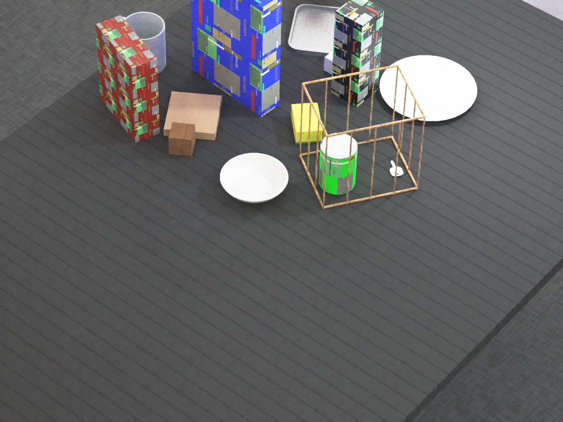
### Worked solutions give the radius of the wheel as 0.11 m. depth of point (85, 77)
5.18 m

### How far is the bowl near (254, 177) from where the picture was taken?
3.8 m

